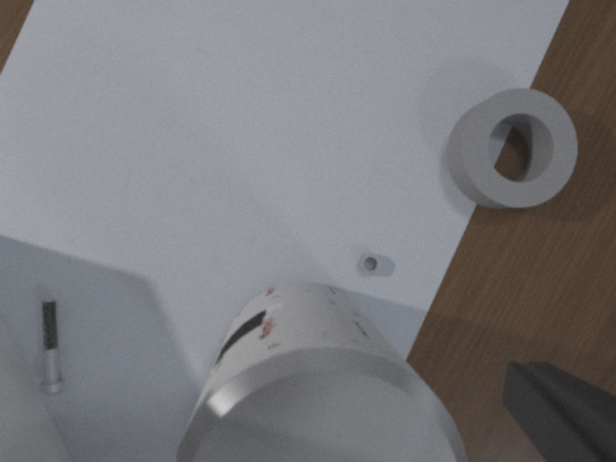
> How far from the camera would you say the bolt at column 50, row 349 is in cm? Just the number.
18.9
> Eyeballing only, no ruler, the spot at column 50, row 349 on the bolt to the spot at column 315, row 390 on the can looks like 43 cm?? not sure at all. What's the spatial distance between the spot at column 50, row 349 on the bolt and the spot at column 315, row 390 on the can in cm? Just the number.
15.4
